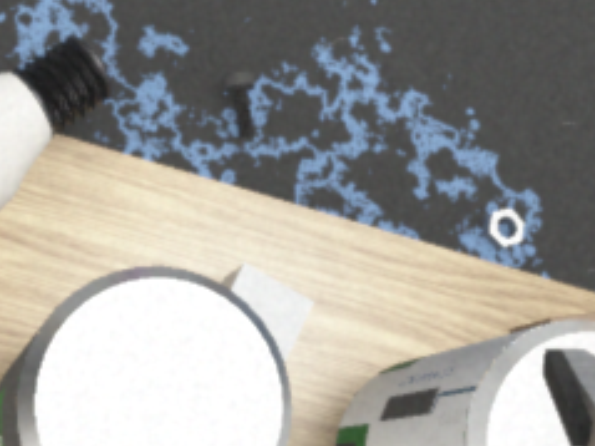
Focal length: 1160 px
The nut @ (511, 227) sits 44.5 cm from the camera.
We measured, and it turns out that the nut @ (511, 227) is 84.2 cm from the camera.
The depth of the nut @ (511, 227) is 84.2 cm.
